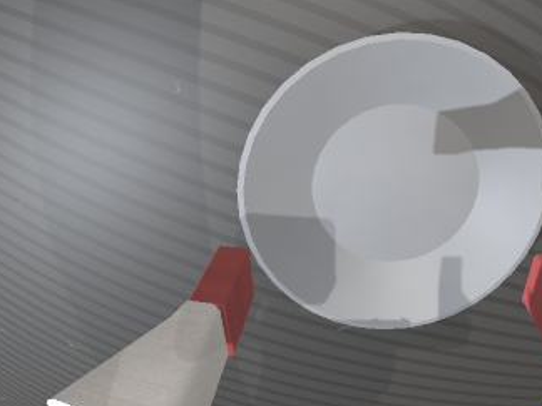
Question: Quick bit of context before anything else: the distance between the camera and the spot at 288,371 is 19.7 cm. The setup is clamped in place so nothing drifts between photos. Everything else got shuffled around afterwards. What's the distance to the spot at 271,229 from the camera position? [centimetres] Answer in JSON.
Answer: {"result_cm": 14.8}

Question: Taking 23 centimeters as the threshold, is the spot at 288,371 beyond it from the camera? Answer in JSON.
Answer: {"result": false}

